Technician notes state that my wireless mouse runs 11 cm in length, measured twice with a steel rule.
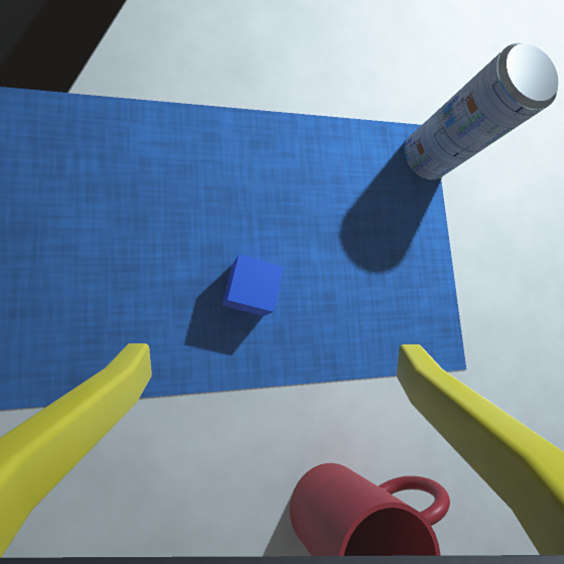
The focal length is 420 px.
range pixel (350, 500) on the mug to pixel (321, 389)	10.3 cm
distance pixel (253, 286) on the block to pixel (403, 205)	18.5 cm
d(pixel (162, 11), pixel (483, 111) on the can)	29.5 cm
